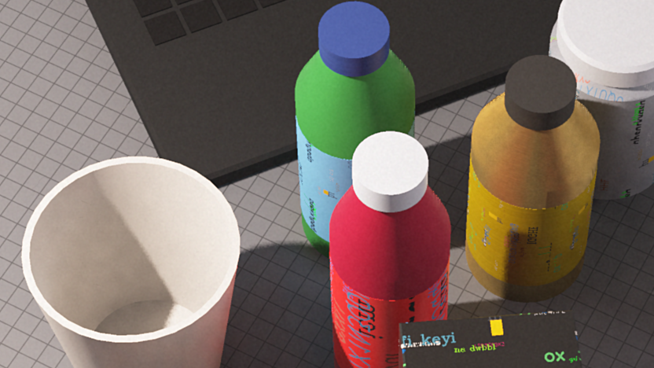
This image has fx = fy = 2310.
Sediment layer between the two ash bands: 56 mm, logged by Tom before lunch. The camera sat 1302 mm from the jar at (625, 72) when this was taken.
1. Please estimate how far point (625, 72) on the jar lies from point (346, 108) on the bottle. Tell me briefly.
The distance from point (625, 72) on the jar to point (346, 108) on the bottle is 162 mm.
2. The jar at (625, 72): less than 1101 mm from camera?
No.
